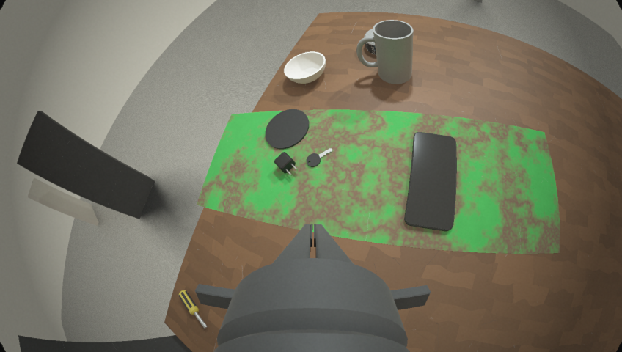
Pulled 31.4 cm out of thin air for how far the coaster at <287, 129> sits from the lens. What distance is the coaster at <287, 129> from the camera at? Roughly 40.8 cm
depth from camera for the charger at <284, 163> Roughly 35.8 cm
